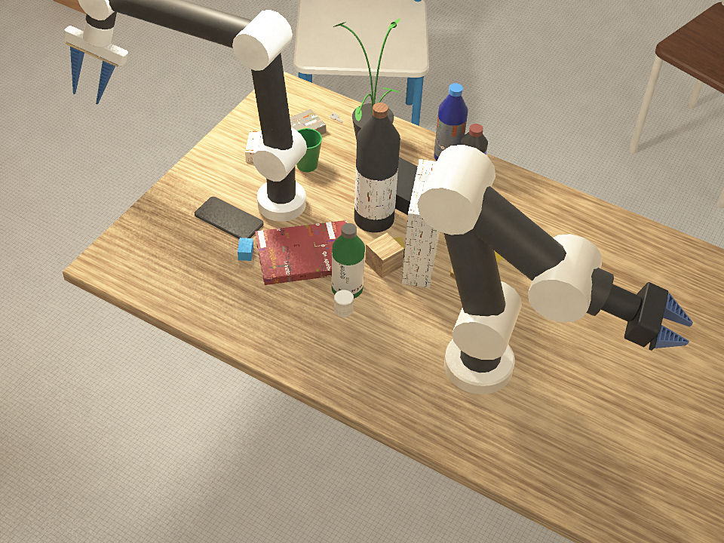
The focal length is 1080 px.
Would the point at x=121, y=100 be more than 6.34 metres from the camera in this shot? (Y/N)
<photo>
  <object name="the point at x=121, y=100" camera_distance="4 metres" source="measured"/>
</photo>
N
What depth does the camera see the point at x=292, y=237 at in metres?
2.26 metres
